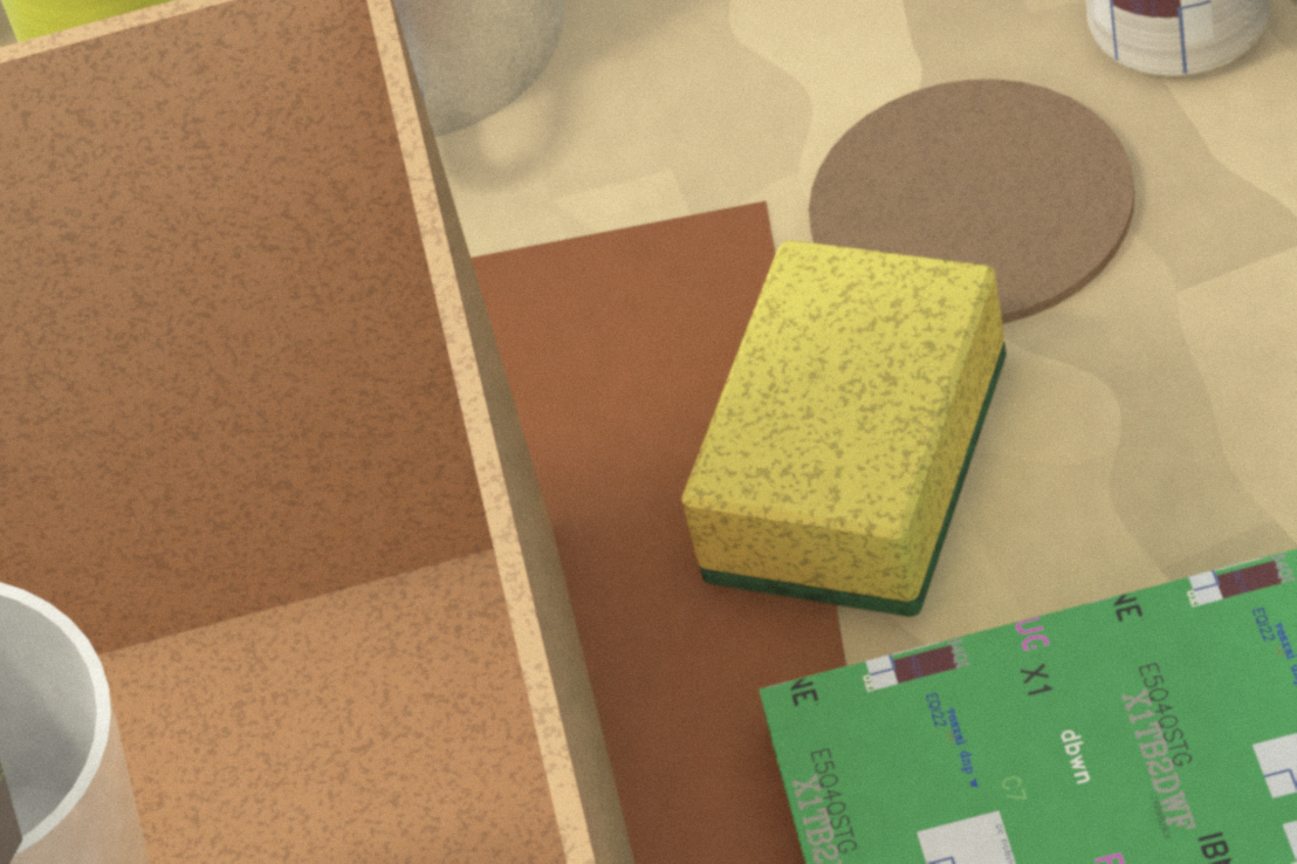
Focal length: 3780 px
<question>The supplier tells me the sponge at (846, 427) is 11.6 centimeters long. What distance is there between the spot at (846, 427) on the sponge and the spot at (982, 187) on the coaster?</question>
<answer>It comes to 14.2 centimeters.</answer>
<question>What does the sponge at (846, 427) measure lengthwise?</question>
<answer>11.6 centimeters end to end.</answer>
